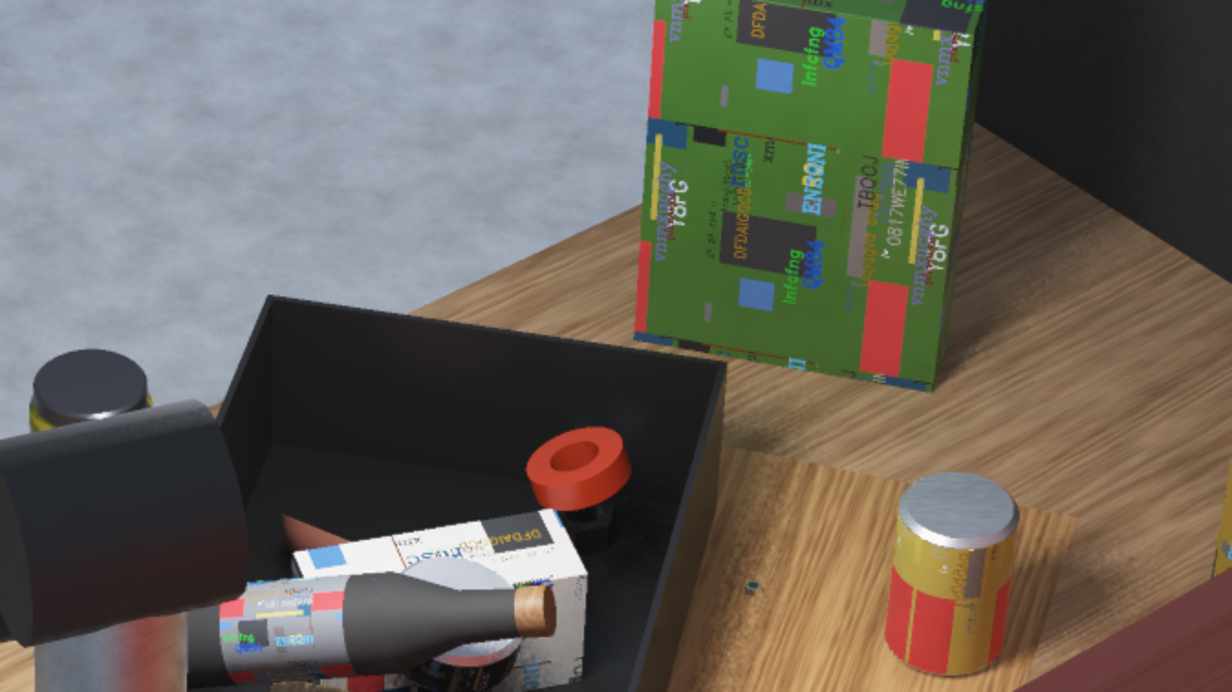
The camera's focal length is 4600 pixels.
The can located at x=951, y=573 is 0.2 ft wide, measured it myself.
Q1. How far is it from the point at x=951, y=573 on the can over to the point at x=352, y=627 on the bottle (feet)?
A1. ~1.1 ft

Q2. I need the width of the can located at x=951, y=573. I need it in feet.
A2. 0.2 ft

